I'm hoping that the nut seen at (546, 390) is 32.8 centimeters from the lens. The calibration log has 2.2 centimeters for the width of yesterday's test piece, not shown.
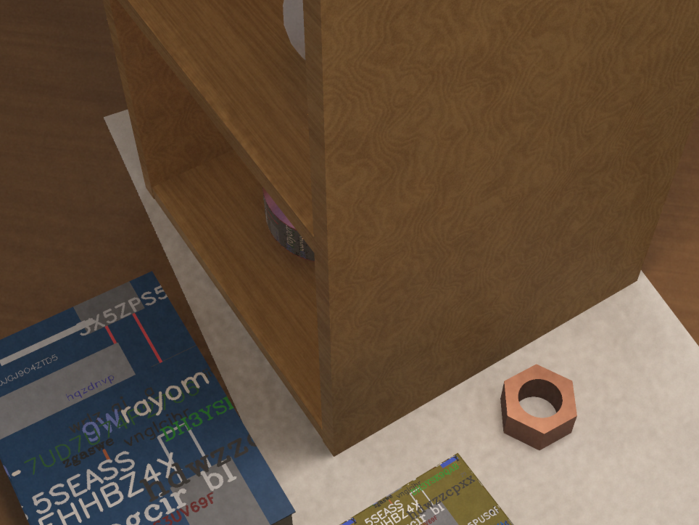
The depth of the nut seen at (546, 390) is 64.7 centimeters.
